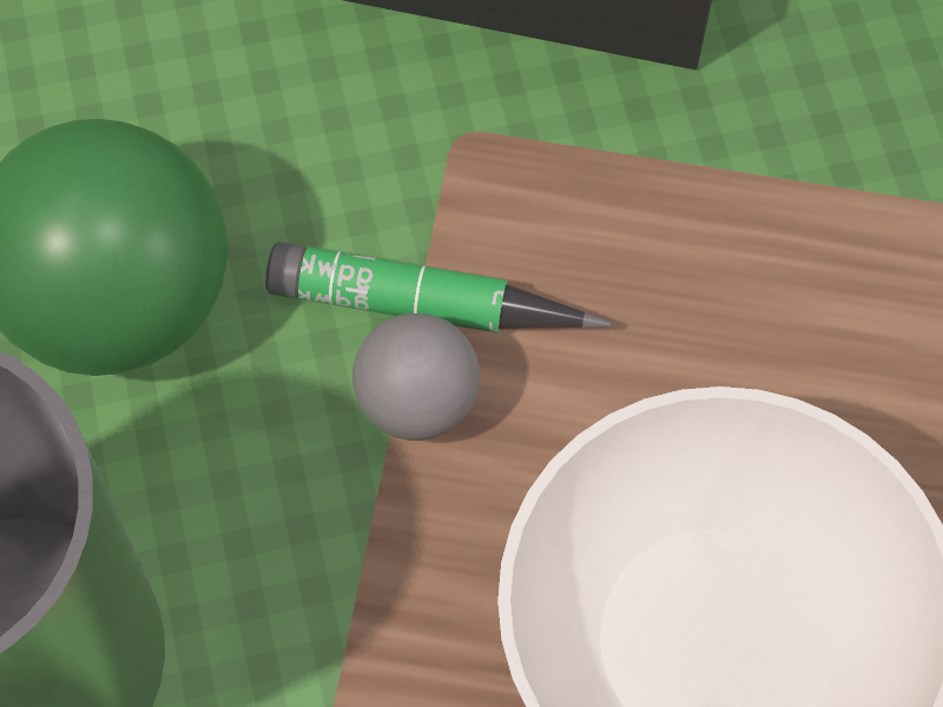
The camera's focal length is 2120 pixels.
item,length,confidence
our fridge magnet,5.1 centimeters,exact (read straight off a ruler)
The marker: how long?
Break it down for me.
Depth ≈ 57.1 cm
Edges: (266, 266), (609, 324)
Size in the image = √((609 - 266)² + (324 - 266)²) = 348 px
Physical size = depth × size in the image / focal length = 57.1 × 348 / 2120 = 9.4 cm
